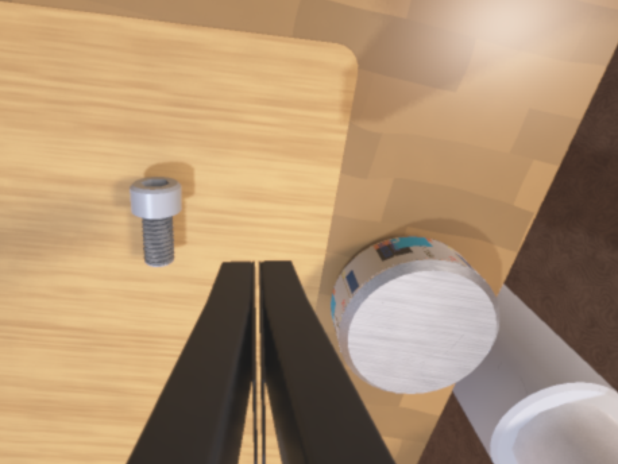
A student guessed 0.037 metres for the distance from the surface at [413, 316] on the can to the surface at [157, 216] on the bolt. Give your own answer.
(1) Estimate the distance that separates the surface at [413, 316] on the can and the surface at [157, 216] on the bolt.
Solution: 0.138 metres
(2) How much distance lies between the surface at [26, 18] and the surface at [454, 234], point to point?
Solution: 0.244 metres
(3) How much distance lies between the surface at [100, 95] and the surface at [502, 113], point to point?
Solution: 0.202 metres
